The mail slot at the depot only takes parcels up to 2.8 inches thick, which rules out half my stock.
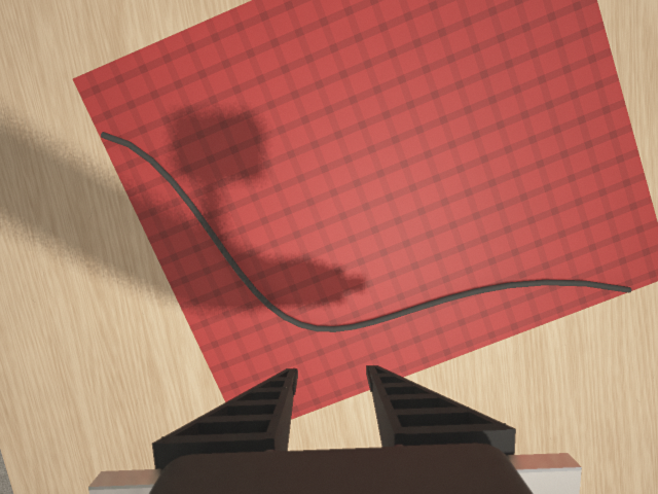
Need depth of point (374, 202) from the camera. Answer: 9.6 inches
